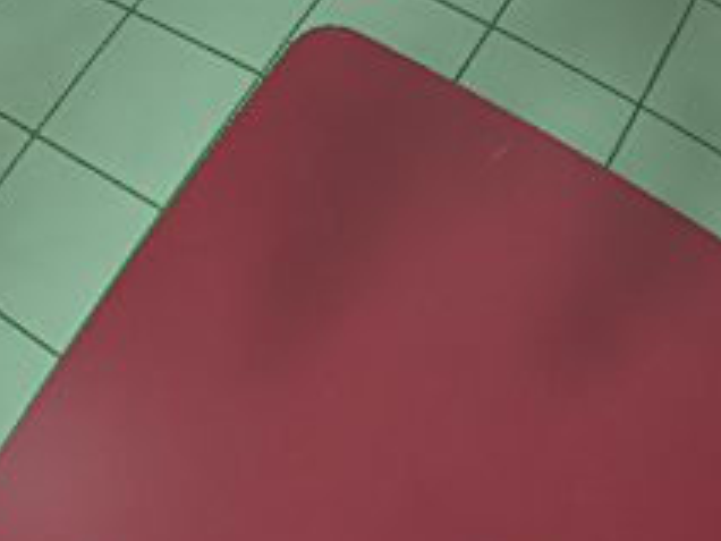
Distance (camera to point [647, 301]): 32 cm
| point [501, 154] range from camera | 33.9 cm |
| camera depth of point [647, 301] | 32 cm |
